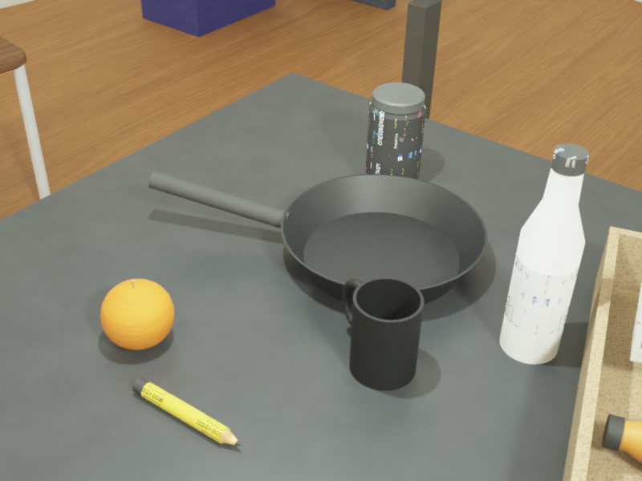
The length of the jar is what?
4.6 inches.

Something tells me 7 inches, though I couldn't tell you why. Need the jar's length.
4.6 inches.

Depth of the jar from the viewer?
40.6 inches.

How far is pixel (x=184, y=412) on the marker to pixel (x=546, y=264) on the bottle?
14.3 inches.

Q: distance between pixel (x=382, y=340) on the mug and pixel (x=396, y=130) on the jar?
13.8 inches.

